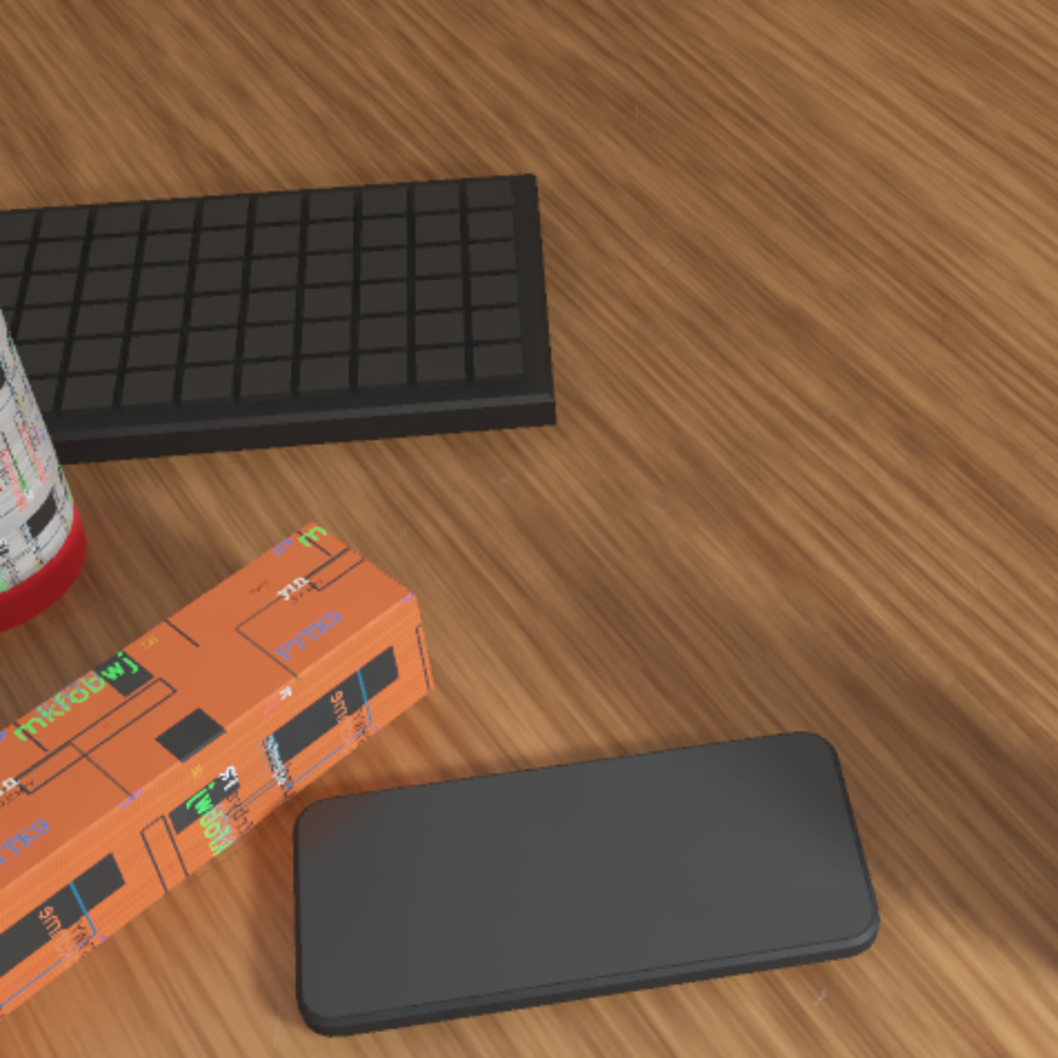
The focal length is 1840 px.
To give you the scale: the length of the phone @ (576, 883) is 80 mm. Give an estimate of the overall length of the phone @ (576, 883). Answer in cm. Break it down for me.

Physical size = 8.0 cm (as stated)
There's nothing to calculate: the length is 8.0 cm.
